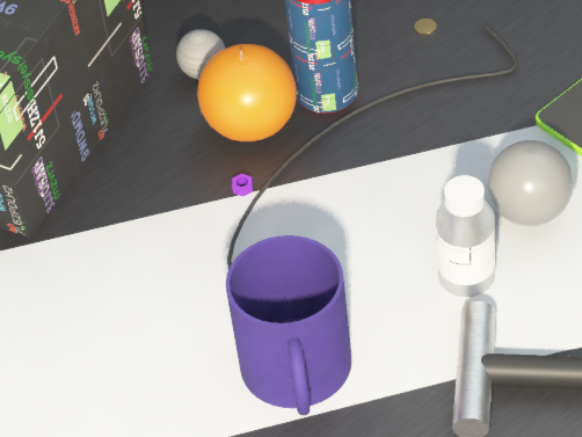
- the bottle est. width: 0.04 m.
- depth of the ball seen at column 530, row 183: 1.57 m.
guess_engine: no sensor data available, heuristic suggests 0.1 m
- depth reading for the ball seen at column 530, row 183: 1.57 m.
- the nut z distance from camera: 1.65 m.
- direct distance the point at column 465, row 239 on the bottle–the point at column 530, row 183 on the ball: 0.08 m.
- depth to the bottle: 1.52 m.
